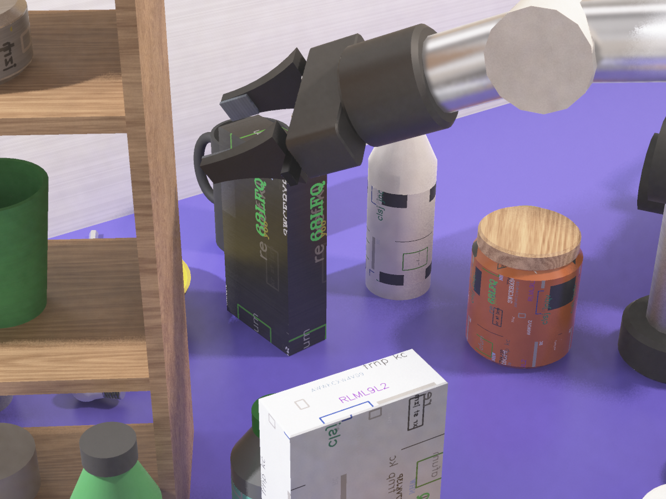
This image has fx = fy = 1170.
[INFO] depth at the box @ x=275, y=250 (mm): 898
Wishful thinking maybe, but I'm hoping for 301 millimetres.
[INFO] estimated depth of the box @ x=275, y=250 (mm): 898
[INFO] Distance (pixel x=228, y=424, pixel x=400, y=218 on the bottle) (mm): 229
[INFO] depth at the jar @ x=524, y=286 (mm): 877
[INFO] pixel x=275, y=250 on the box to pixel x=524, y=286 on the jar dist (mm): 191
